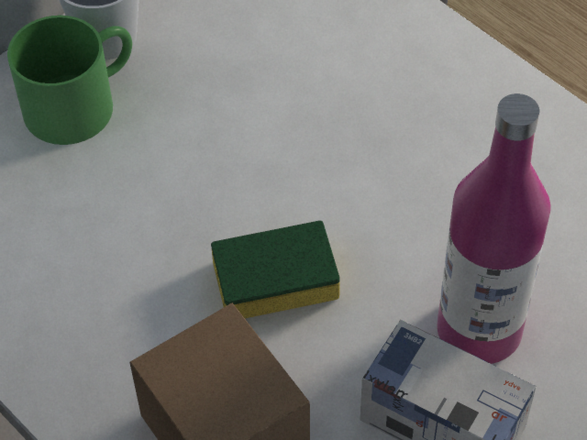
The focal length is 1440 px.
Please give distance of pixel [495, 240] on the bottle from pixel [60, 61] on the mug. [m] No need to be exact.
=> 0.54 m
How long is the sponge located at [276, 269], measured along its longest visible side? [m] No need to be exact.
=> 0.11 m
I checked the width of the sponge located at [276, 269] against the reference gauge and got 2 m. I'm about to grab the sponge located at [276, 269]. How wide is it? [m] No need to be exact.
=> I think there's been a mix-up: it looks like 0.07 m, not 2 m.
